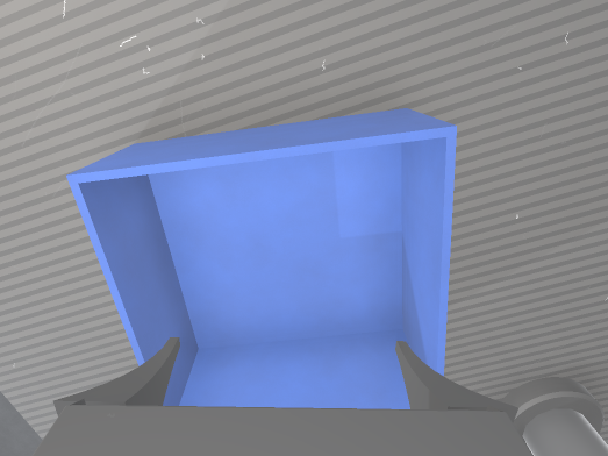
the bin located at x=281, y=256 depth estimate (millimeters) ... 292
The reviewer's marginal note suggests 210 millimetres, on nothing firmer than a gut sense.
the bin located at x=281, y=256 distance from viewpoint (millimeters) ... 292
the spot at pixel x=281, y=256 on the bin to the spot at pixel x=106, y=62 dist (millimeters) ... 174
